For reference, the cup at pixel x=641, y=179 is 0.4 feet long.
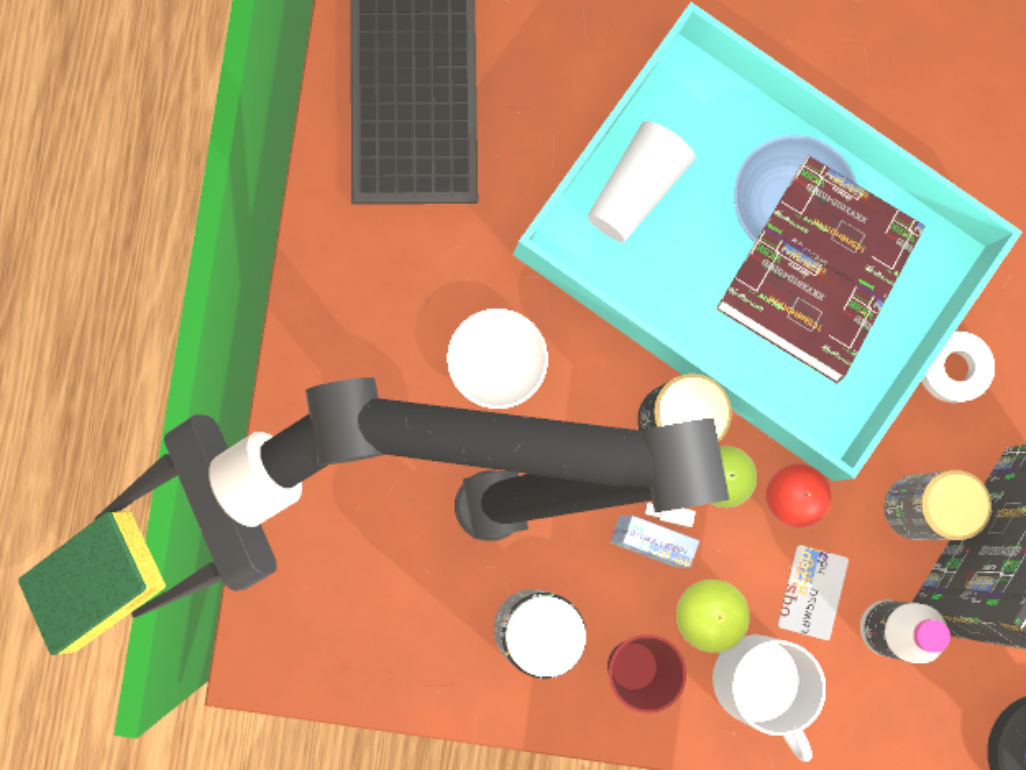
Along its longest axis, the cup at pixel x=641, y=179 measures 0.4 feet.
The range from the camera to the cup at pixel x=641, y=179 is 5.2 feet.
